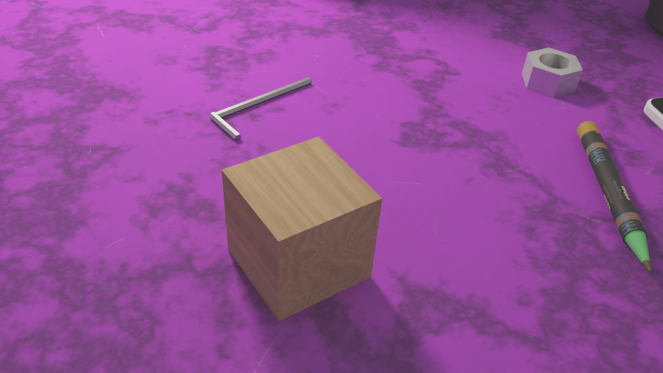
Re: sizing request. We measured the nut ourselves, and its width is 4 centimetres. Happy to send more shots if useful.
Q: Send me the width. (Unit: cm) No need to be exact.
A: 4 centimetres
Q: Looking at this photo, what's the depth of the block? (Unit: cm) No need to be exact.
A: 27 centimetres
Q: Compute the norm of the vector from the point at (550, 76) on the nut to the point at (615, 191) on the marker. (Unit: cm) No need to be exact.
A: 12 centimetres
